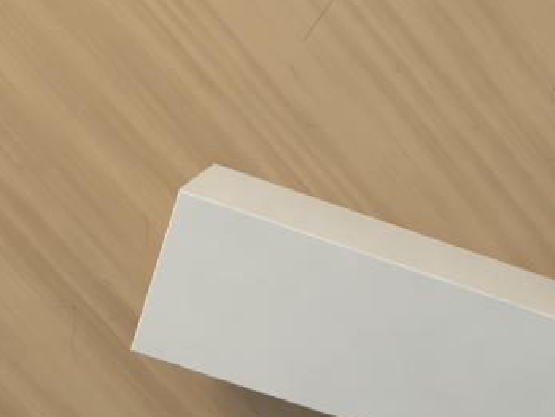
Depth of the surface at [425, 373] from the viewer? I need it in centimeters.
Roughly 21.6 centimetres
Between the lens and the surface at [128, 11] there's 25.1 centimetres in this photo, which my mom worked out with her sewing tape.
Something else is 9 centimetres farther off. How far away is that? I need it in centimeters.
34.1 centimetres
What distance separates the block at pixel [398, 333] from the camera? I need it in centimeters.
Roughly 21.5 centimetres
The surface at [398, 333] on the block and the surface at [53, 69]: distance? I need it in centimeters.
Roughly 14 centimetres
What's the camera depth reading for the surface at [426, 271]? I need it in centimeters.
Roughly 21.2 centimetres
